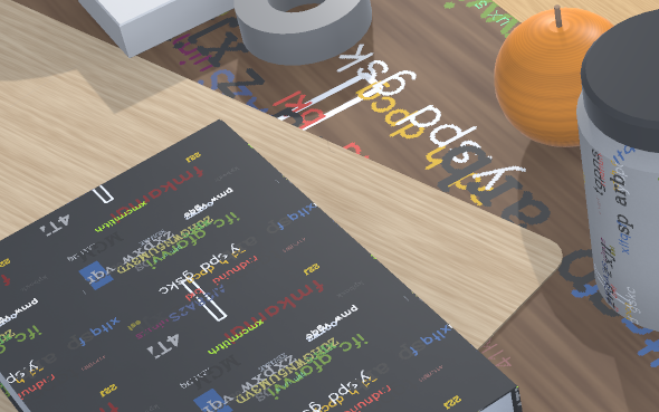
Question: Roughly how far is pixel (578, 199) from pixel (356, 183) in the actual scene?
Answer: approx. 0.097 m

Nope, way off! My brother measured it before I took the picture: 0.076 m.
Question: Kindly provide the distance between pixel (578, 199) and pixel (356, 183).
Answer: 0.076 m

